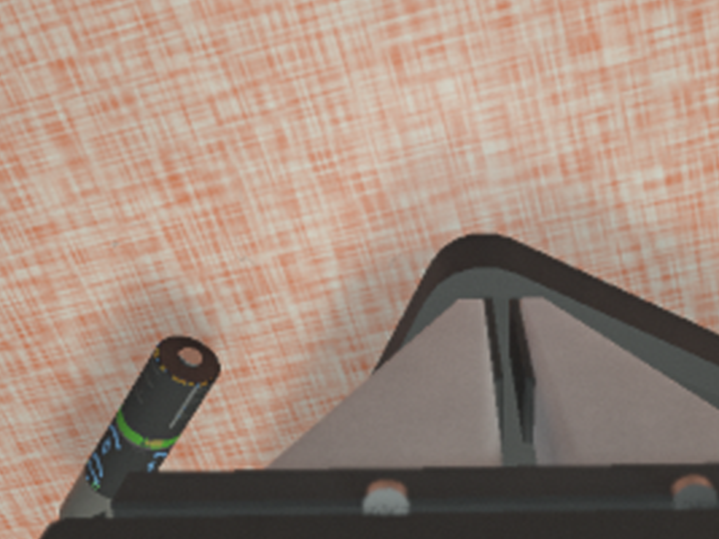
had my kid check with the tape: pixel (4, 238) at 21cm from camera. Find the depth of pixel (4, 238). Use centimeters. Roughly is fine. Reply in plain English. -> 21cm, going by the figure you gave.
